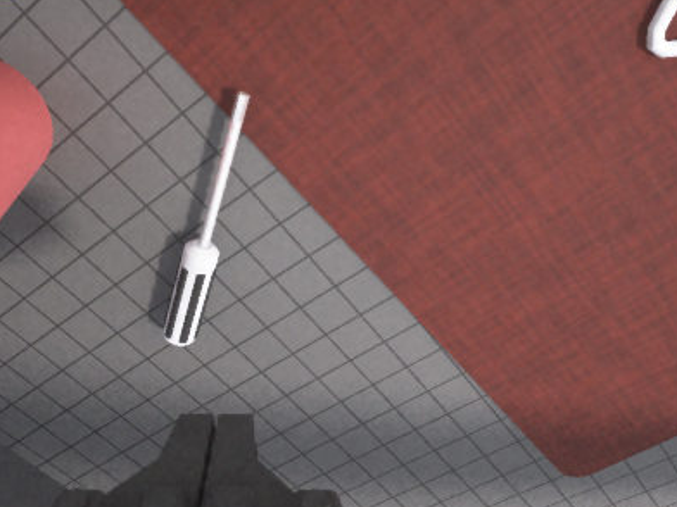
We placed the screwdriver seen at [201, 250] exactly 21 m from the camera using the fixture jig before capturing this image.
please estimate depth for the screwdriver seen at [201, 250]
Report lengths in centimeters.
It looks closer to 21.4 cm, so I'd double-check that 21 m.
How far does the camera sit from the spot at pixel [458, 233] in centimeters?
About 22.8 cm.
